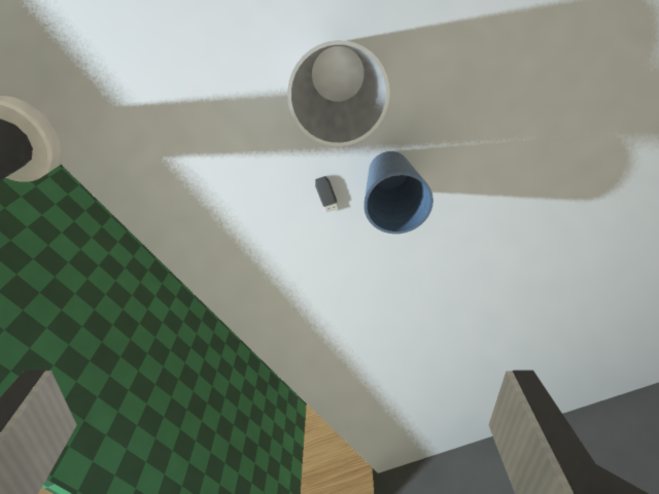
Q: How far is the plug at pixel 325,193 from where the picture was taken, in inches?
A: Roughly 19in from the viewpoint.
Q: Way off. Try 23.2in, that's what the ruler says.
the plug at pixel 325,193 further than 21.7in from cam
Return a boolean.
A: True
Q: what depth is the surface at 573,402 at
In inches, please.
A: 32.8in from the camera.
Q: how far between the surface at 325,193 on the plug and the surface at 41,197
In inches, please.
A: Straight line: 23.7in.
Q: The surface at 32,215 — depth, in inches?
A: The depth is 30.7in.
